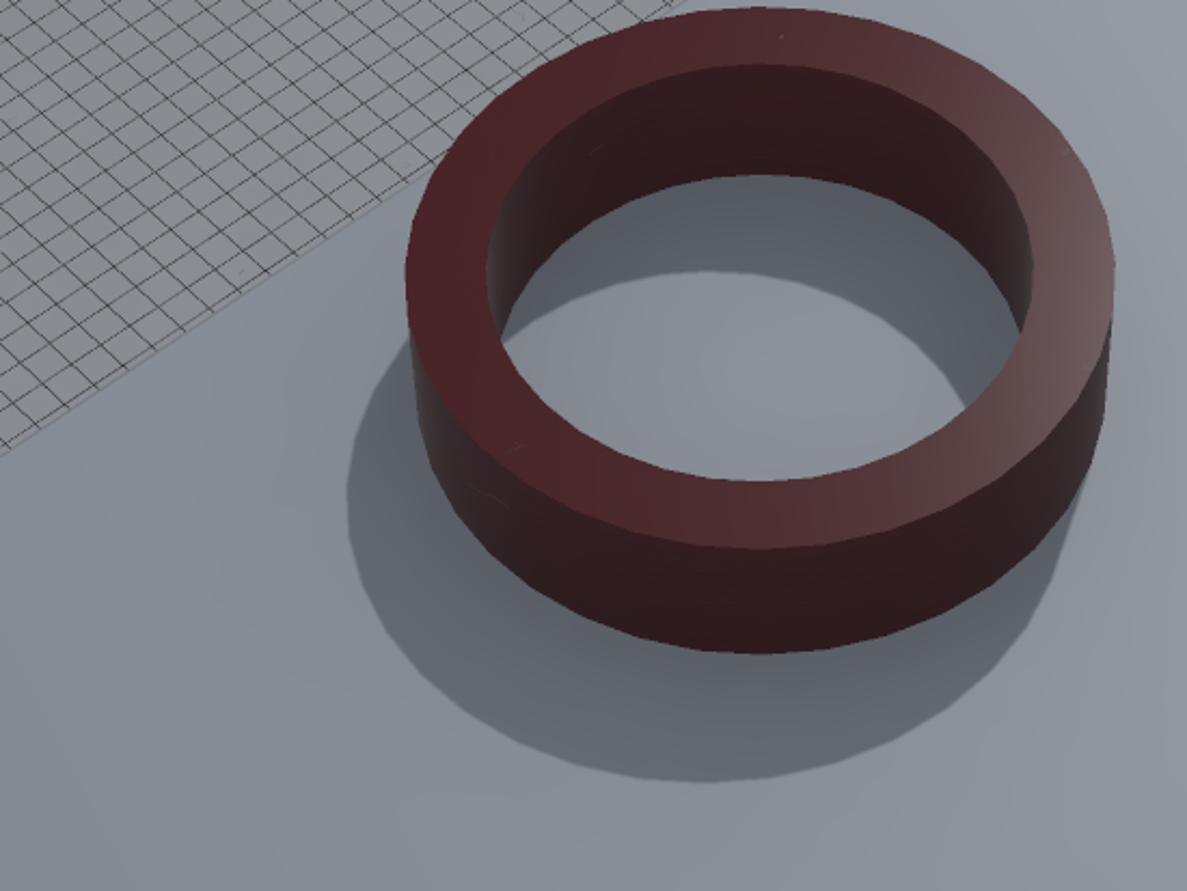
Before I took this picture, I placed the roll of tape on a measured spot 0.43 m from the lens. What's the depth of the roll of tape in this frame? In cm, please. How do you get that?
Distance from the camera = 43.0 cm (from the question)
So the depth is 43.0 cm.
